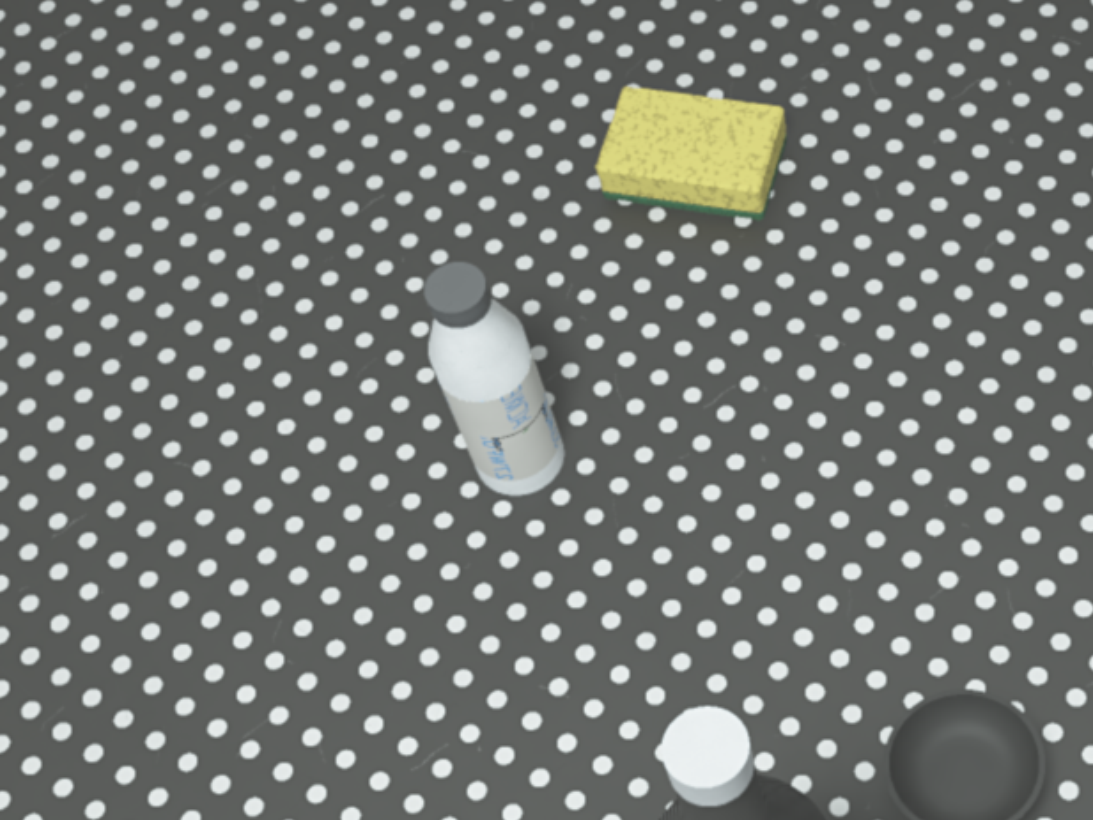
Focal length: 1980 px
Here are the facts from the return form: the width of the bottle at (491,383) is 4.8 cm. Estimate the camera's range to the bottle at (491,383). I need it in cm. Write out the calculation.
Physical size = 4.8 cm (as stated)
Endpoints: (444, 396), (533, 360)
Size in the image = √((533 - 444)² + (396 - 360)²) = 96 px
Depth = focal length · physical size / size in the image = 1980 · 4.8 / 96 = 99.0 cm
